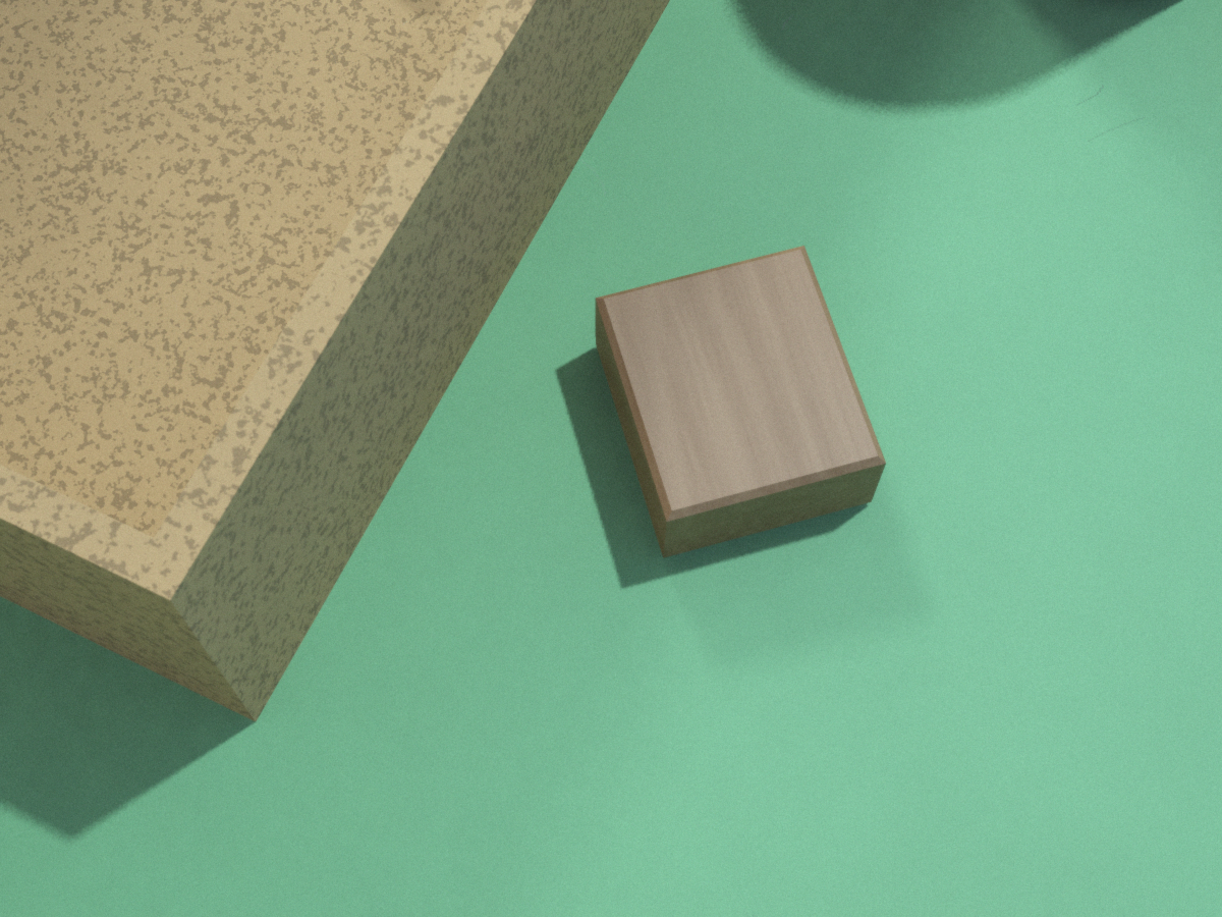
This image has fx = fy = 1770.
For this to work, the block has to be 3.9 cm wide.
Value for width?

4.7 cm

